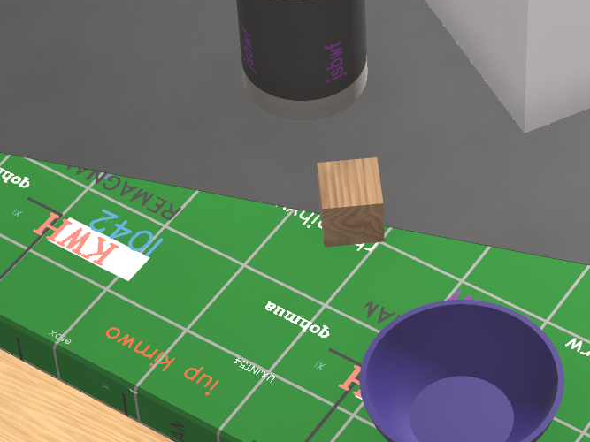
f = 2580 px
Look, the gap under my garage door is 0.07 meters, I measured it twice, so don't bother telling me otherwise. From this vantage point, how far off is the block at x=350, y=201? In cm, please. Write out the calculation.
Real size ≈ 3.2 cm
Edges: (319, 205), (382, 199)
Size in pixels = √((382 − 319)² + (205 − 199)²) = 63 px
Depth = focal length × real size ÷ size in pixels = 2580 × 3.2 ÷ 63 = 131.0 cm
